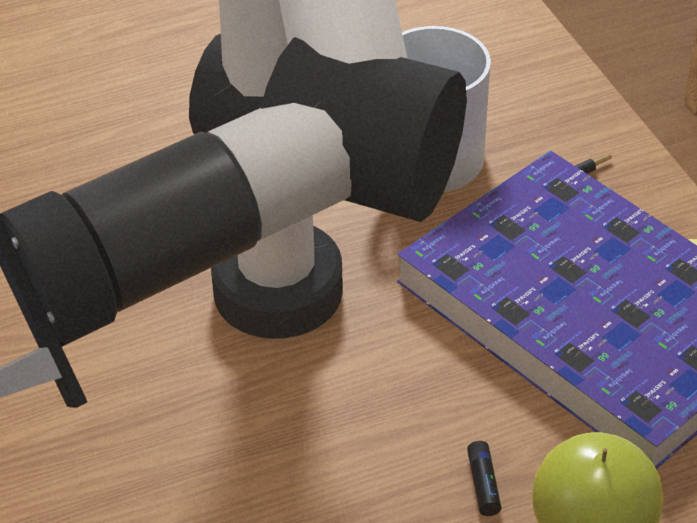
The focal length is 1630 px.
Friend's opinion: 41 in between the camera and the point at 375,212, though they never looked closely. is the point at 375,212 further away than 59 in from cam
no

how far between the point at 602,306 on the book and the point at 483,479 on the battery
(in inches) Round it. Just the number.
6

